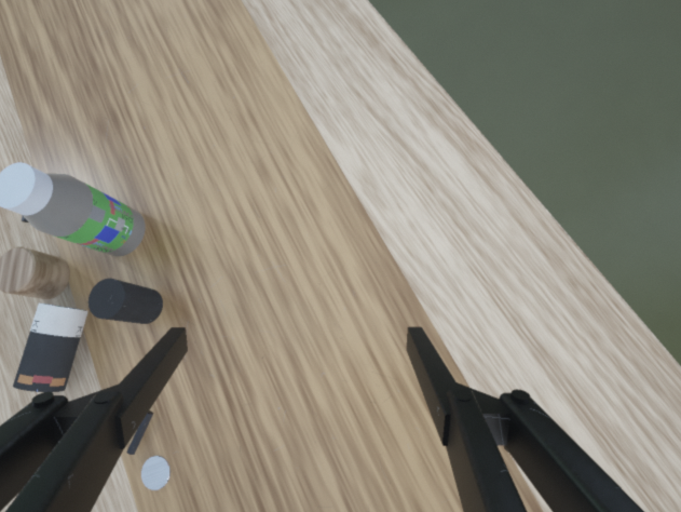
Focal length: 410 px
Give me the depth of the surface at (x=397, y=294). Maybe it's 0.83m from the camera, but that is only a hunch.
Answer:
Along the camera's viewing axis, the surface at (x=397, y=294) is 0.29m out.
